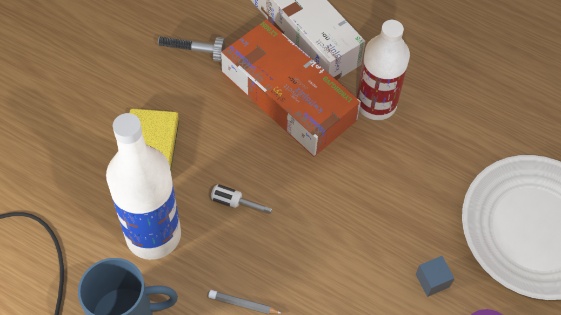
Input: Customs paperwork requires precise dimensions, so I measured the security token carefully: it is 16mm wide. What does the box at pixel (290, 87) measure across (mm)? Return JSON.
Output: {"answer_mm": 106}
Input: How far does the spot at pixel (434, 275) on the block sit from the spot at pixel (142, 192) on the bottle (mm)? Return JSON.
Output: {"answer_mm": 410}
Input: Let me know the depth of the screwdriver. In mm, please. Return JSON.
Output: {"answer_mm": 1237}
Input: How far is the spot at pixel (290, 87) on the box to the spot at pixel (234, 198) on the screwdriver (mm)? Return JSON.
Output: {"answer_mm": 186}
